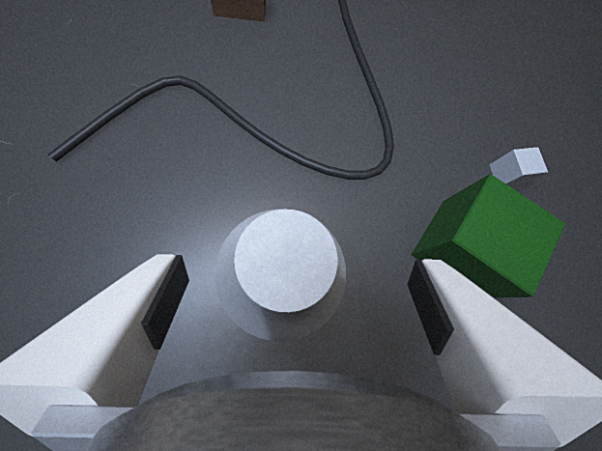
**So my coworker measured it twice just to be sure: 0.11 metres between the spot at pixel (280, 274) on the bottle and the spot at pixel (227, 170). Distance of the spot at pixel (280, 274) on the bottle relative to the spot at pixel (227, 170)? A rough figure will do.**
0.11 metres

